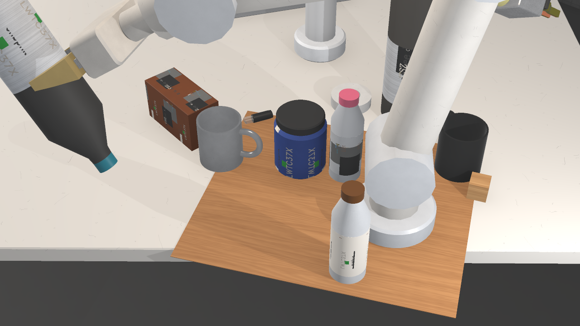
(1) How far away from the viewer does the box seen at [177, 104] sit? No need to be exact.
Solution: roughly 127 centimetres
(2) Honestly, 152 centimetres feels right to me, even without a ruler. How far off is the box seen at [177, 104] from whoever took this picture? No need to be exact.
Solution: roughly 127 centimetres
